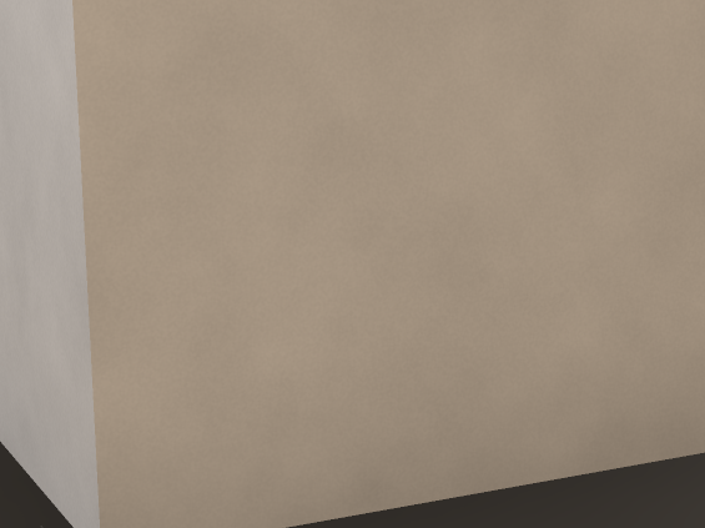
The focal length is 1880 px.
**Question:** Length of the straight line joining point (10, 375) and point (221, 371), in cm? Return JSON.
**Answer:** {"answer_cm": 8.1}

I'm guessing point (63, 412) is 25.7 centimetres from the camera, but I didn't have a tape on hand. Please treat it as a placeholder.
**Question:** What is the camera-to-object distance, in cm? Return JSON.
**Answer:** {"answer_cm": 42.2}

